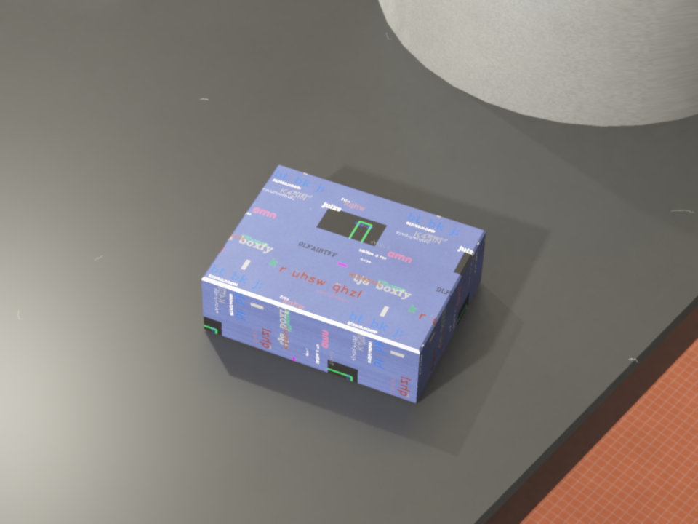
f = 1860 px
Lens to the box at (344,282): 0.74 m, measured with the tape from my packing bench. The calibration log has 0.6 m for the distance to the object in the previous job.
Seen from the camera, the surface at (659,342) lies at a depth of 0.77 m.
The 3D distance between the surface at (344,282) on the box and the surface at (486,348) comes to 0.07 m.
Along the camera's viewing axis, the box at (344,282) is 0.74 m out.
